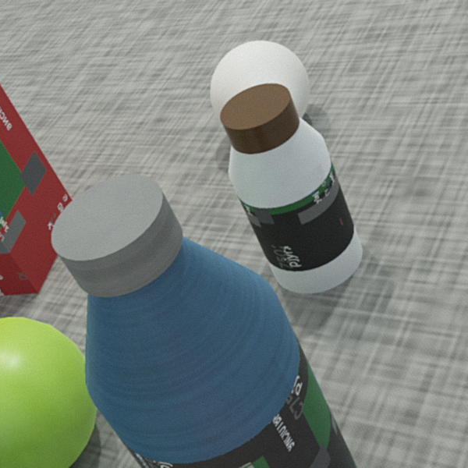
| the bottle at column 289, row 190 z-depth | 34 centimeters |
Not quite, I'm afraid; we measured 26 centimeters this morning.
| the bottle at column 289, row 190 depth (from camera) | 26 centimeters |
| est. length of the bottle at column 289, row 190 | 7.5 centimeters |
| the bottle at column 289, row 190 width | 3.1 centimeters |
